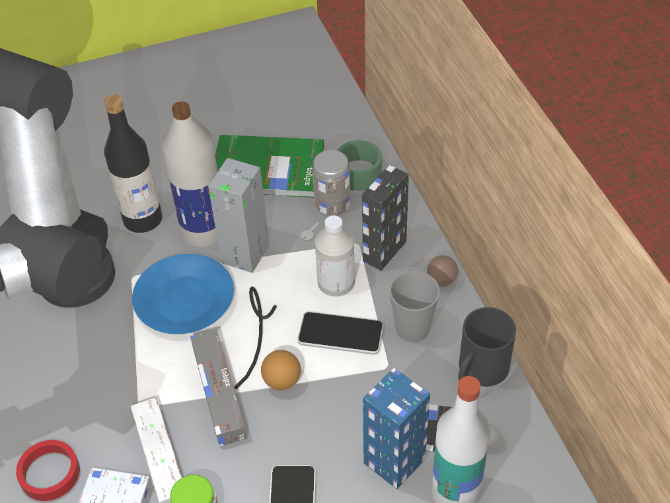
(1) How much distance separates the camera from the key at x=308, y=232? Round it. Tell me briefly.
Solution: 6 ft.
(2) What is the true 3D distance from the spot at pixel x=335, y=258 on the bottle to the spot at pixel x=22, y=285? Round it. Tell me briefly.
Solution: Around 2 ft.
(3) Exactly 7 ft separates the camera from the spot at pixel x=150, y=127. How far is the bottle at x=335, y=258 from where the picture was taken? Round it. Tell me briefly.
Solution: The depth is 6 ft.
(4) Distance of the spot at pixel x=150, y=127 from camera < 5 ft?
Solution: No
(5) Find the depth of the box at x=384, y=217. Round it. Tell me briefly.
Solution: The camera is 6 ft from the box at x=384, y=217.
